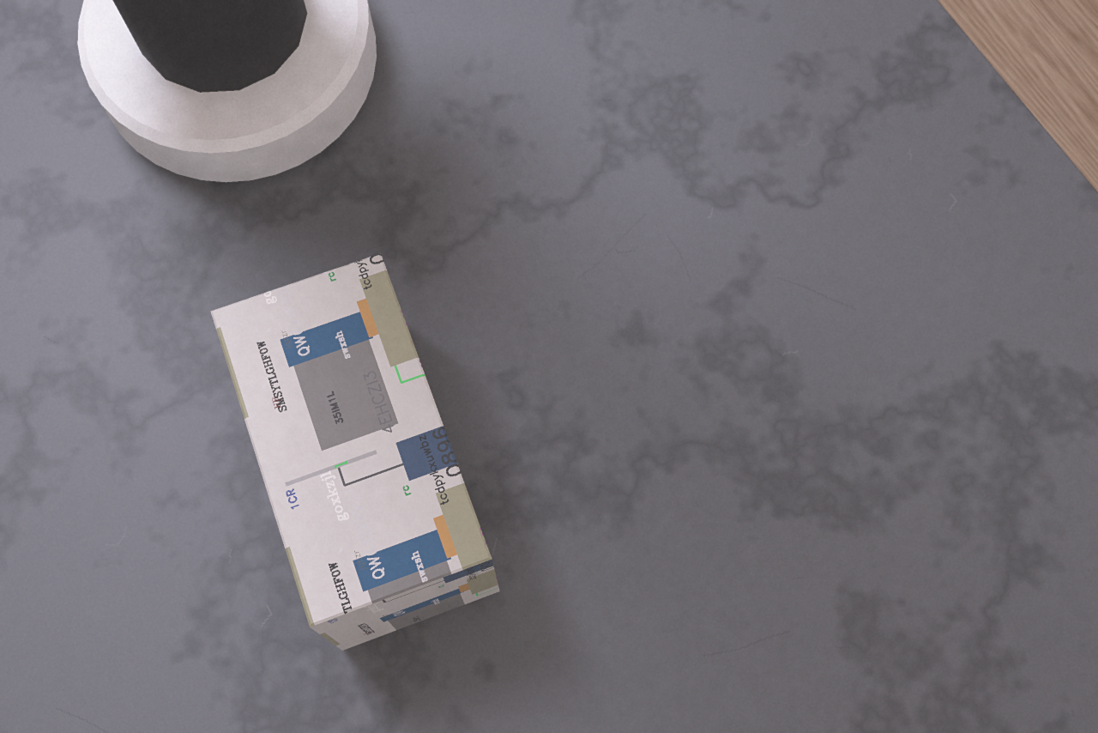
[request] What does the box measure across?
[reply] about 6.5 centimetres
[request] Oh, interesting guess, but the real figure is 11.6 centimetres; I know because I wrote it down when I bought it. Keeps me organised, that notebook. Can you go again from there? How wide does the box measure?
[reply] 11.6 centimetres
